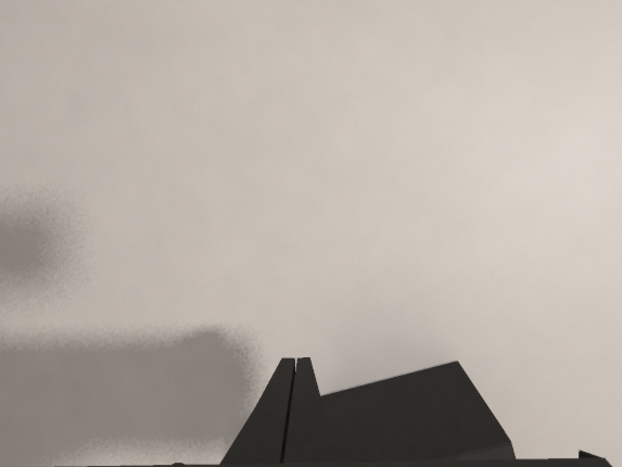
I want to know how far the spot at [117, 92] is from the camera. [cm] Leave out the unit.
23.7
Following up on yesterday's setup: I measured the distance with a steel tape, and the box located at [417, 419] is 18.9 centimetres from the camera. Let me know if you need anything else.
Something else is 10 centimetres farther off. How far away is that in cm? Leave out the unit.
28.9
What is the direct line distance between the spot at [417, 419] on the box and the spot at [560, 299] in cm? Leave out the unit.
9.5
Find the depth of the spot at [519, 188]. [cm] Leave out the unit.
22.6
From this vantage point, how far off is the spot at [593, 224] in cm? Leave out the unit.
22.5
